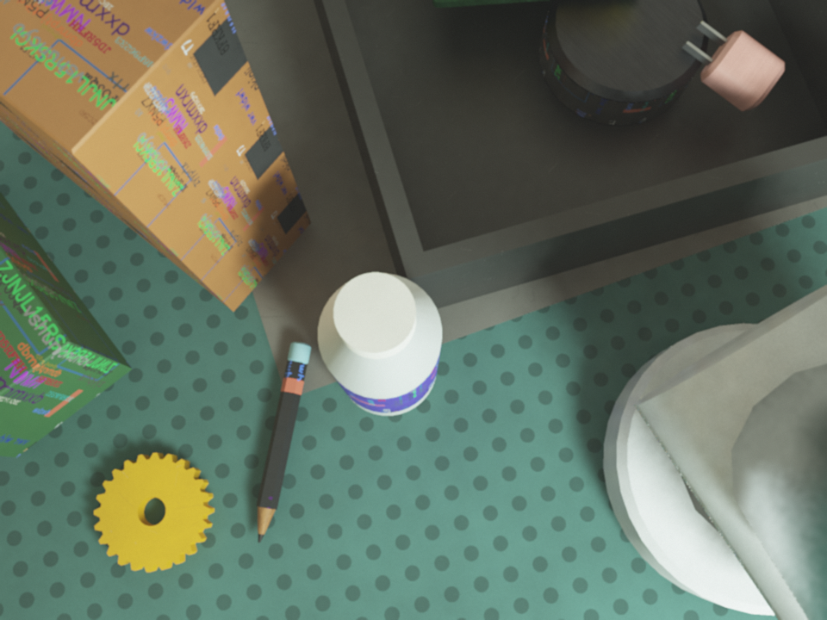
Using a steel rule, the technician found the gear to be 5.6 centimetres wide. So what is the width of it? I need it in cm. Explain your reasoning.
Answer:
Physical span ≈ 5.6 cm, as given
No estimate is needed, so the answer is 5.6 cm.
